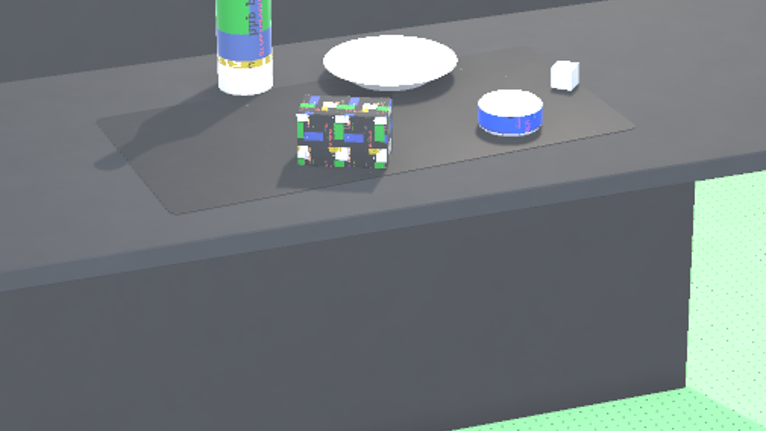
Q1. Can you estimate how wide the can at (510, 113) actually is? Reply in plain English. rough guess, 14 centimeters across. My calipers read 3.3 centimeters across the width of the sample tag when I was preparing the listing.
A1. The width of the can at (510, 113) is 8 centimeters.

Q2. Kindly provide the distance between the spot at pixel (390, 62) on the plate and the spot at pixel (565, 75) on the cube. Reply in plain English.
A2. The vector from the spot at pixel (390, 62) on the plate to the spot at pixel (565, 75) on the cube has a length of 26 centimeters.

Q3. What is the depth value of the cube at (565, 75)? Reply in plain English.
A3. Along the camera's viewing axis, the cube at (565, 75) is 329 centimeters out.

